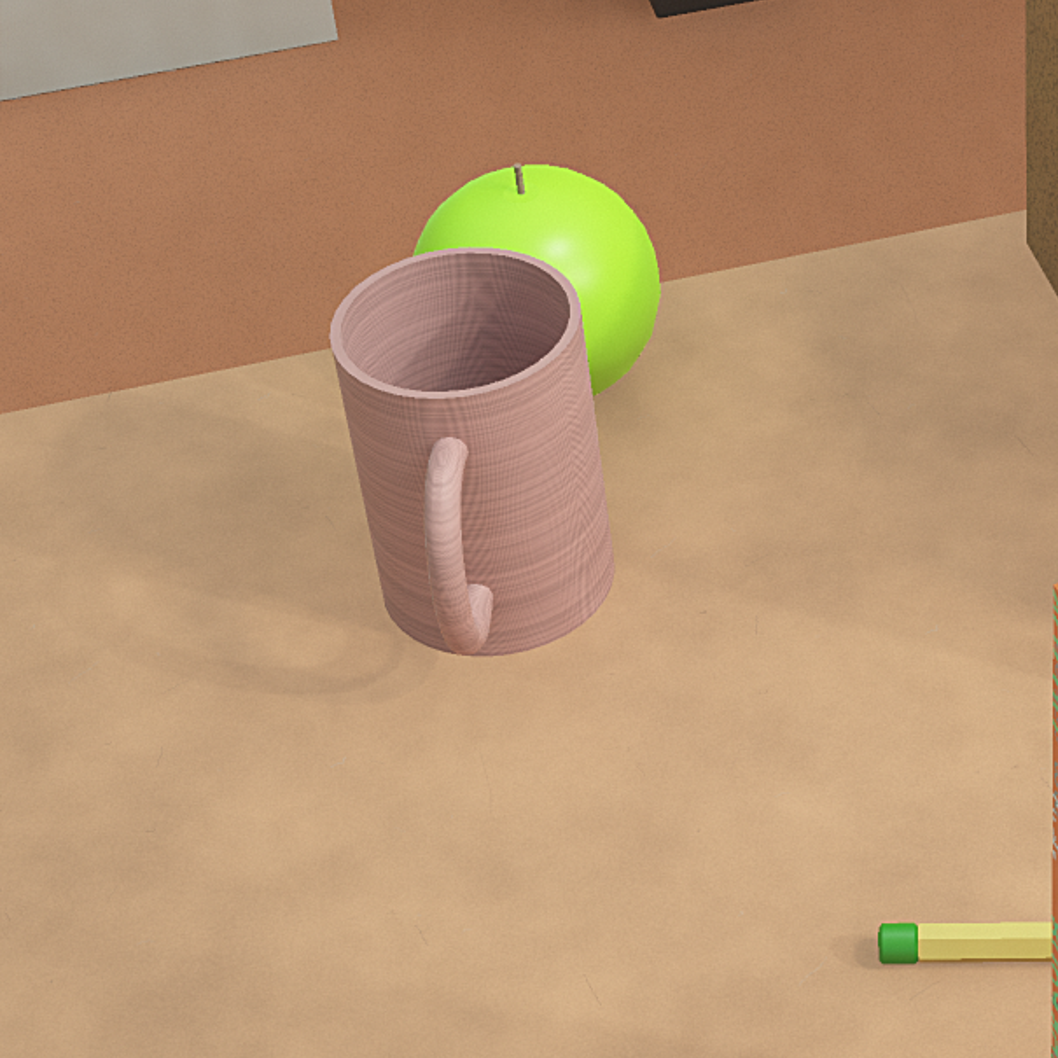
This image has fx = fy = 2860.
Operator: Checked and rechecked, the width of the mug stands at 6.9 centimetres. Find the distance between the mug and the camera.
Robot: In camera coordinates, the mug has a depth of 79.9 centimetres.
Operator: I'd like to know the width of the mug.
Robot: The width across the mug works out to 6.9 centimetres.
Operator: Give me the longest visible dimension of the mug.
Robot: The longest visible dimension of the mug is 12 centimetres.
